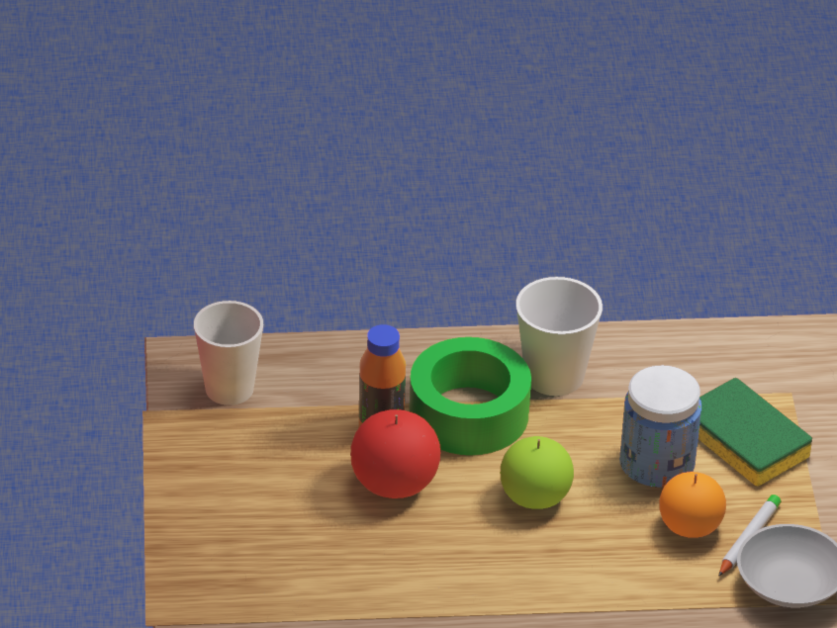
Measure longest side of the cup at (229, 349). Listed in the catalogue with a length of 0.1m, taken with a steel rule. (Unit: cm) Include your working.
True size = 10.0 cm, as given
No estimate is needed, so the answer is 10.0 cm.
